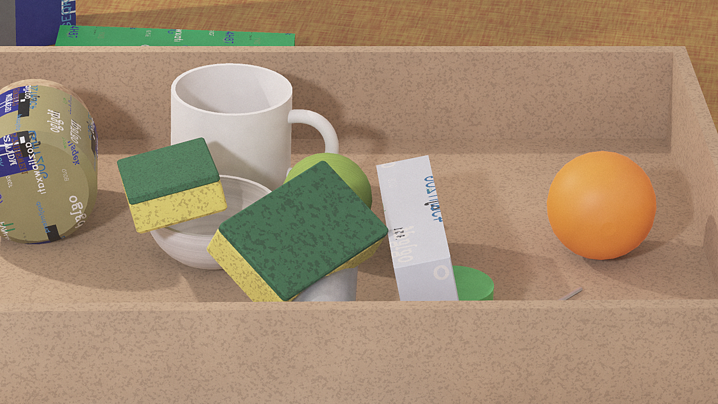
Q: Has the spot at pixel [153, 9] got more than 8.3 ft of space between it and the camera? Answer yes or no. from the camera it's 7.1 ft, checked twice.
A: No
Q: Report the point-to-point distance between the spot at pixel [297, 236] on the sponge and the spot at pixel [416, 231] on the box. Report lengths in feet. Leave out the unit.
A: 0.2
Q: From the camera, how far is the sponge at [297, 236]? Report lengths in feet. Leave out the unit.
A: 5.7
